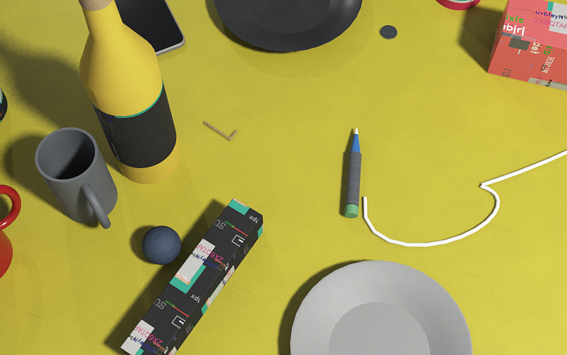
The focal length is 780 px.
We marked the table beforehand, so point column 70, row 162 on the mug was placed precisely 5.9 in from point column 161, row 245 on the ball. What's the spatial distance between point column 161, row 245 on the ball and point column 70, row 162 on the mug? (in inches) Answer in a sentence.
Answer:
As the crow flies, point column 161, row 245 on the ball to point column 70, row 162 on the mug is 5.9 in.
